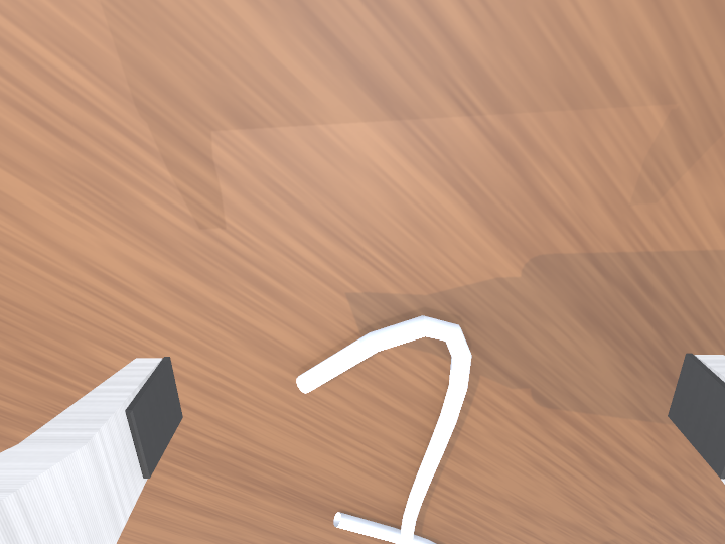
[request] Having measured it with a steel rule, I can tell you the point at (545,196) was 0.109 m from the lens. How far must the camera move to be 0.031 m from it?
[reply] 0.078 m
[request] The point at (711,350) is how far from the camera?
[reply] 0.144 m
